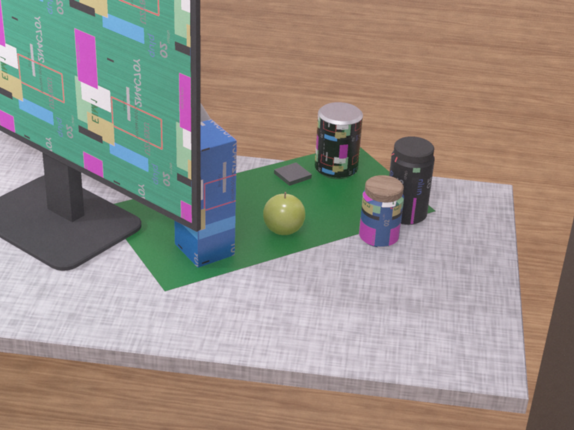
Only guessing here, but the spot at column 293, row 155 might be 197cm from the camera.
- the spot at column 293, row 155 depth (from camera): 363cm.
